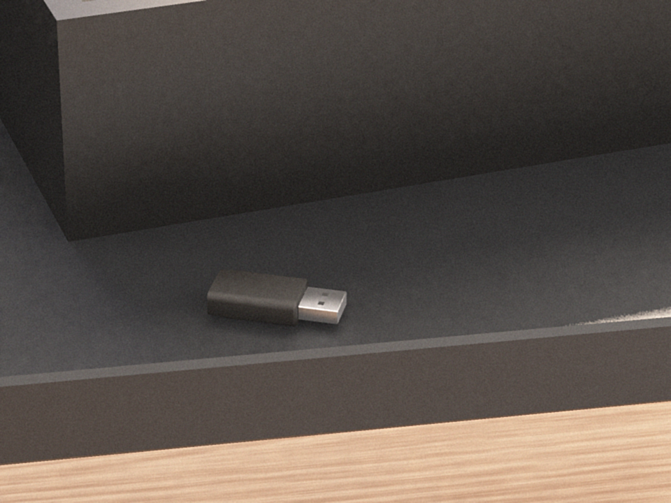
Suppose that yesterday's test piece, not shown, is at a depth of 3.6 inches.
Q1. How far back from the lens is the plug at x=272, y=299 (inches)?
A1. 28.3

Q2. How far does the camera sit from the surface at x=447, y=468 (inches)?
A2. 77.3

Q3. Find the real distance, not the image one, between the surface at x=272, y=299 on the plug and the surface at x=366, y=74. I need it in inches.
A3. 3.7

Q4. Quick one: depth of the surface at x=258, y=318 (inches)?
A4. 28.3

